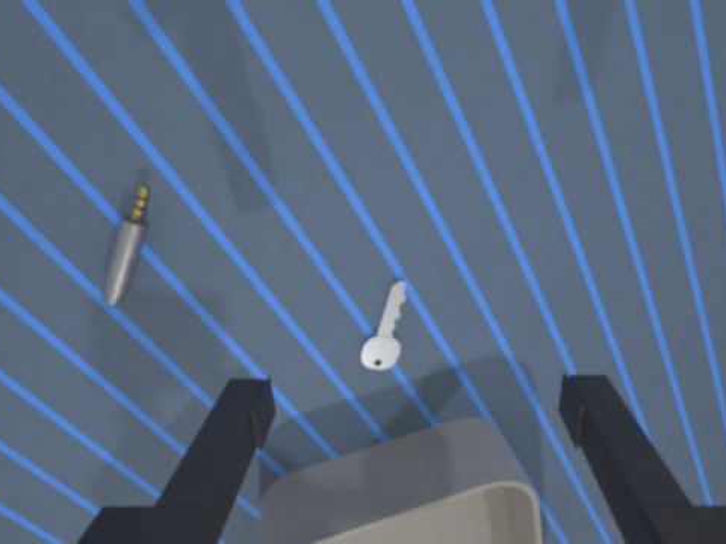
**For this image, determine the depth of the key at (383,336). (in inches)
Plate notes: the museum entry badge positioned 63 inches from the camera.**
9 inches

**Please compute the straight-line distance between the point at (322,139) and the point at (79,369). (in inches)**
6 inches

